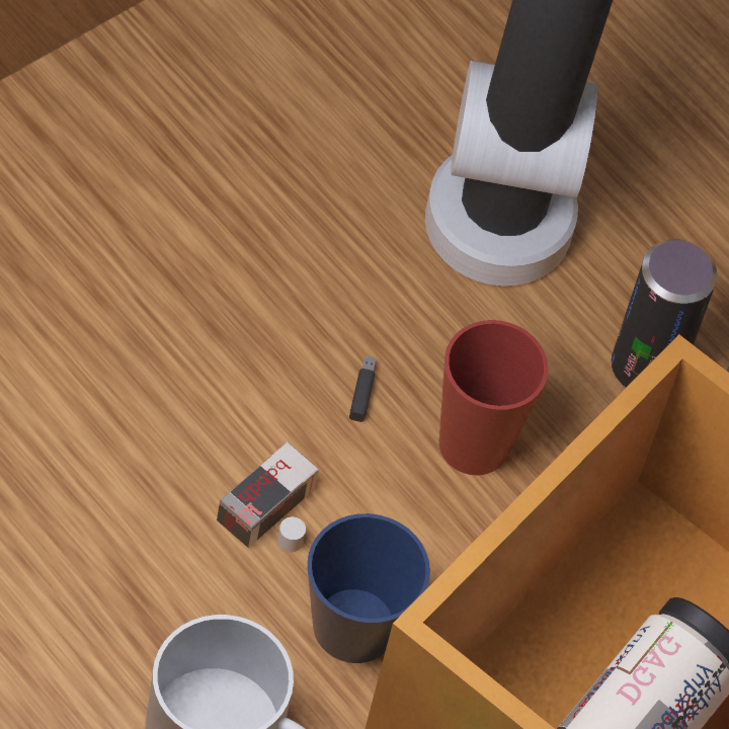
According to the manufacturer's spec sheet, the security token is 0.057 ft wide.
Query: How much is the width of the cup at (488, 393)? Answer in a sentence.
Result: It's about 0.2 ft across.
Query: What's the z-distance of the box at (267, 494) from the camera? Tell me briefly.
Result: Depth: 8 ft.
